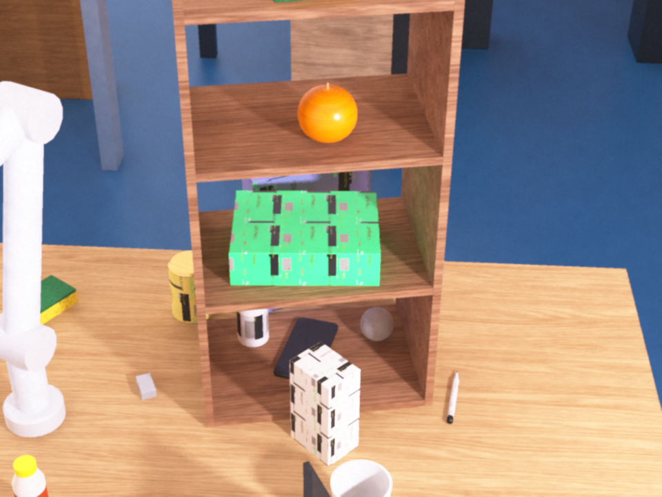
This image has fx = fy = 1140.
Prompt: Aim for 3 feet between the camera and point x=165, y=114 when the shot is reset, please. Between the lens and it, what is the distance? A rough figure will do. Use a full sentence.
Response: The distance from the camera to point x=165, y=114 is 13 feet.

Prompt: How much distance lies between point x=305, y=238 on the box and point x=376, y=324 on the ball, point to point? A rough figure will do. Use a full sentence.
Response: From point x=305, y=238 on the box to point x=376, y=324 on the ball it is 1 foot.

